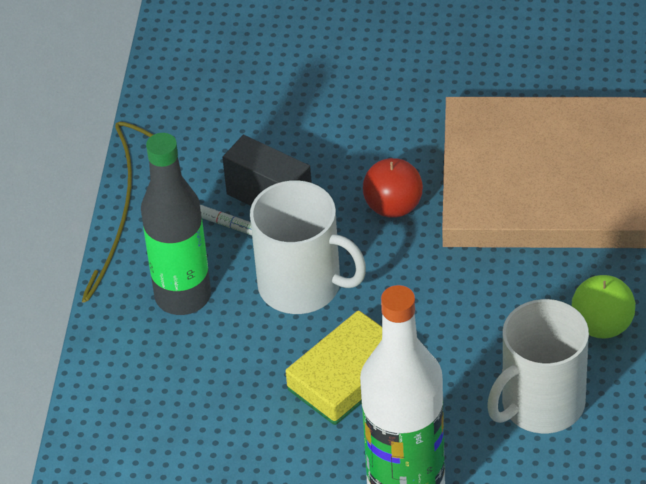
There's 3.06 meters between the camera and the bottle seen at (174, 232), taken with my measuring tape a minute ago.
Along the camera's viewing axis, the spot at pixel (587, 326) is 2.97 meters out.
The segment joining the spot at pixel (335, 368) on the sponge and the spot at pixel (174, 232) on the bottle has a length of 0.25 meters.
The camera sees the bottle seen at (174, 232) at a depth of 3.06 meters.
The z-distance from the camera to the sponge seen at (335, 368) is 3.06 meters.
